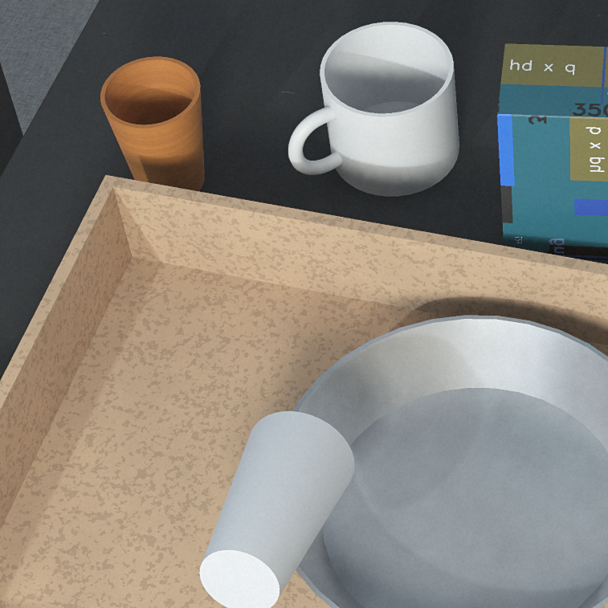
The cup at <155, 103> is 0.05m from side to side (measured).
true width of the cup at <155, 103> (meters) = 0.05
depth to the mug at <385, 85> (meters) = 1.2
